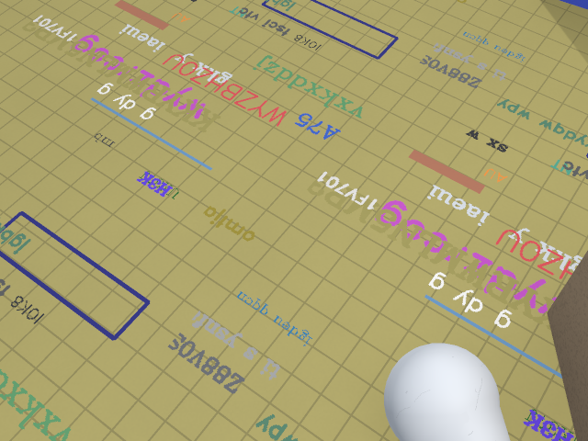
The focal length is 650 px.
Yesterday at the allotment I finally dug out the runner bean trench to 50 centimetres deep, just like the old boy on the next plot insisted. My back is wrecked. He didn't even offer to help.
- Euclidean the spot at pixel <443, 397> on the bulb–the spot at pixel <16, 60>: 21.8 centimetres.
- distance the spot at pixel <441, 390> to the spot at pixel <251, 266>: 7.9 centimetres.
